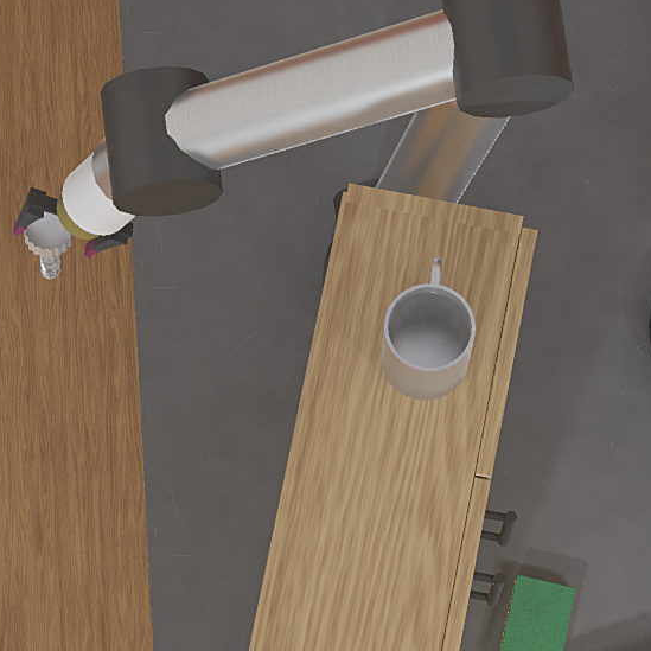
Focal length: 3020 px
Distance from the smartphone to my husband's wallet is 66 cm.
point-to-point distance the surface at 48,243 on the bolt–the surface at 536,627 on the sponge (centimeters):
65
